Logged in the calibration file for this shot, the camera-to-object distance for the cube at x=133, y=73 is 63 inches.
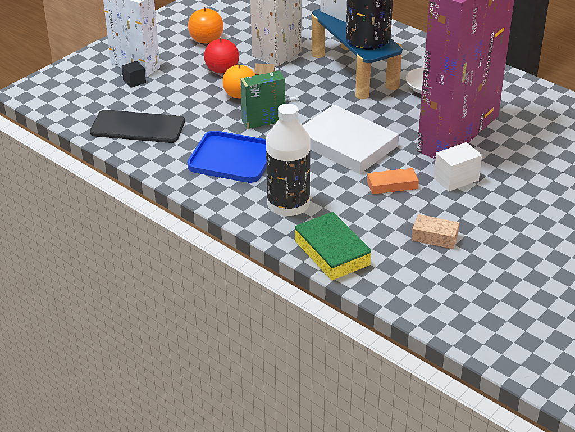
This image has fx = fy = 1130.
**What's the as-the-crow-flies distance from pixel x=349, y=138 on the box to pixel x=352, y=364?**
I get 26.5 inches.

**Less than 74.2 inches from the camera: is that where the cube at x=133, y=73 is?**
yes

